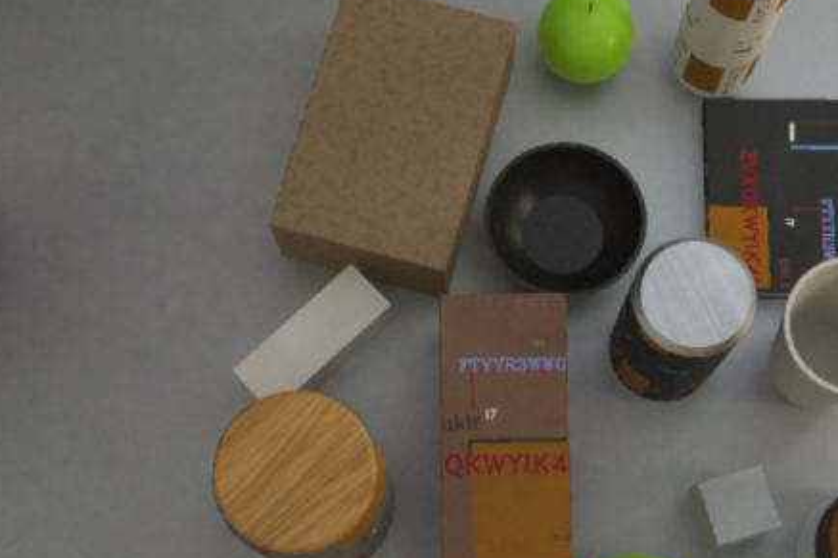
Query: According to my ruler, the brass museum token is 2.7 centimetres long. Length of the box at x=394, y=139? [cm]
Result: 16.6 centimeters.
